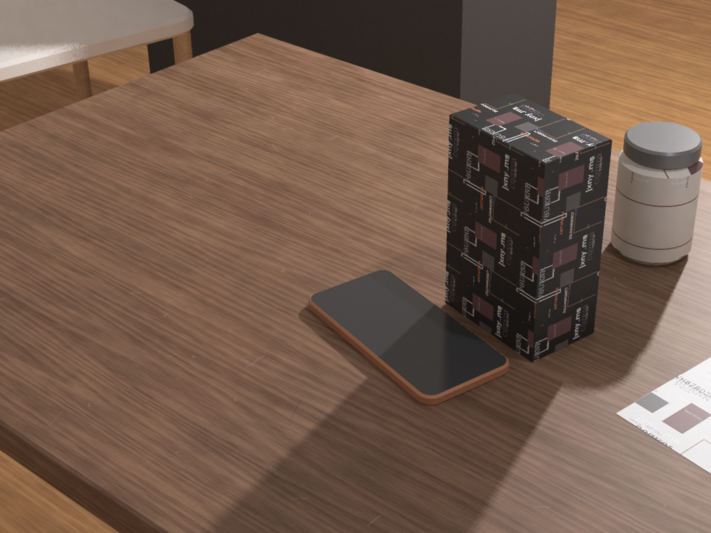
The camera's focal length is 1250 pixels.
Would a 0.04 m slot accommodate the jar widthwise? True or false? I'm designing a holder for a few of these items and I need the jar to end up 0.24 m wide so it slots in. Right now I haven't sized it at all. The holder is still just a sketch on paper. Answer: False.
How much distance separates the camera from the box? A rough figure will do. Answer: About 0.85 m.
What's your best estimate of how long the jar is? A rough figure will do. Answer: About 0.11 m.
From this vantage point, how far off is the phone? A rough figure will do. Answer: About 0.91 m.
